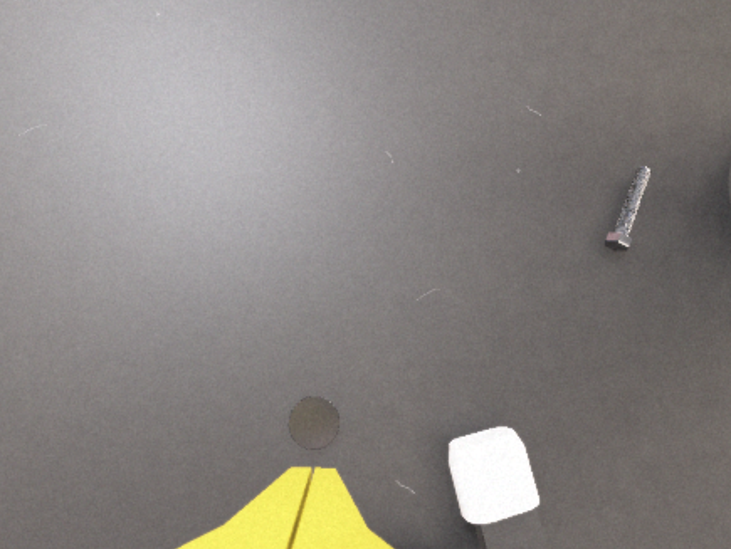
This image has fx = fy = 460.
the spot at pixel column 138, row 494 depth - 6.5in.
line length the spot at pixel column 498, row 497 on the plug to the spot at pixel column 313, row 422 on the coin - 2.8in.
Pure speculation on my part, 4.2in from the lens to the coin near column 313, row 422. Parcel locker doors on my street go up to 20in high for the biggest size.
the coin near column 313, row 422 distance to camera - 6.9in.
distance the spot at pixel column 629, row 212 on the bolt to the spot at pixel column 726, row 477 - 4.6in.
